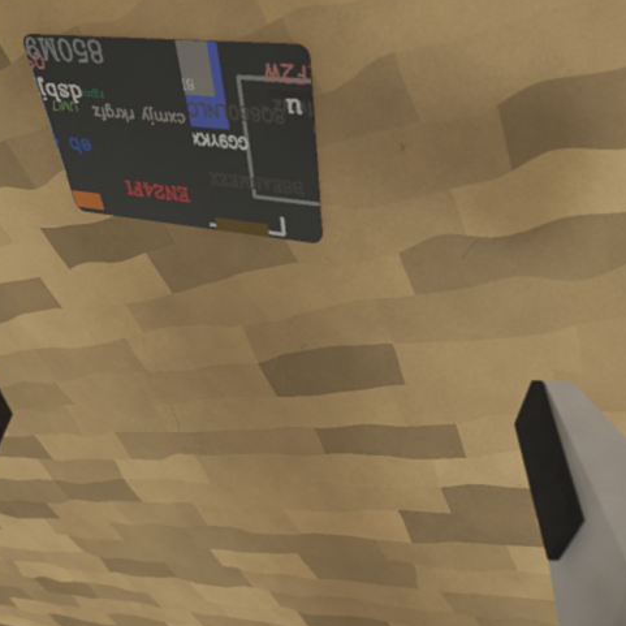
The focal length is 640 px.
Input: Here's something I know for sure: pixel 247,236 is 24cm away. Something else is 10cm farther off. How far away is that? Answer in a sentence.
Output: That would be 34cm.
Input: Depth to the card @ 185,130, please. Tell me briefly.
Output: Depth: 22.2cm.
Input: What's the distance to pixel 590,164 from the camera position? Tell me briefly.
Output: Depth: 17.9cm.
